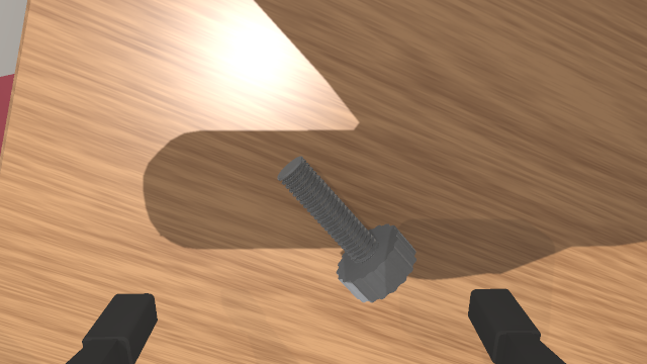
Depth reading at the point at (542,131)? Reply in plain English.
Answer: I'd estimate 138 mm.
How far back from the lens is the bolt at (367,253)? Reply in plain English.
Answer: The bolt at (367,253) sits about 135 mm away.
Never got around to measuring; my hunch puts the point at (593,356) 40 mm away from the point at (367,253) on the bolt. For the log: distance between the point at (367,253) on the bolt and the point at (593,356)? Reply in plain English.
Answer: ~106 mm
